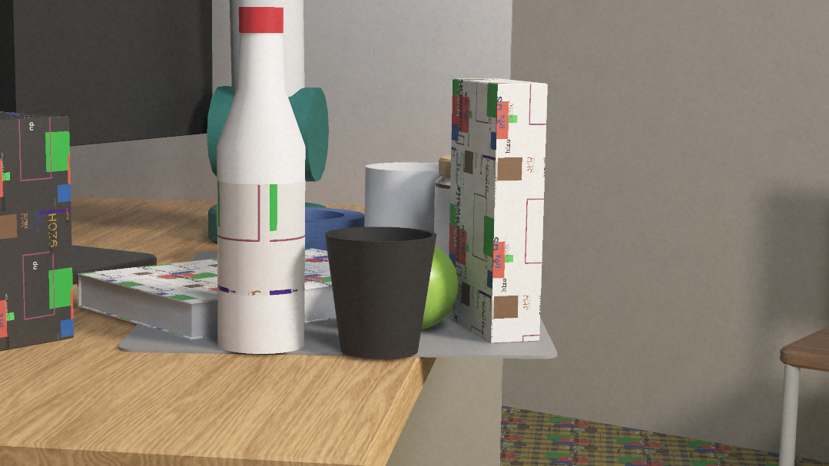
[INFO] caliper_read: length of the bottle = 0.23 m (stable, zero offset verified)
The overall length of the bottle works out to 0.23 m.
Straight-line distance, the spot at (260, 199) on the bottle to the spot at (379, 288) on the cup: 0.098 m.
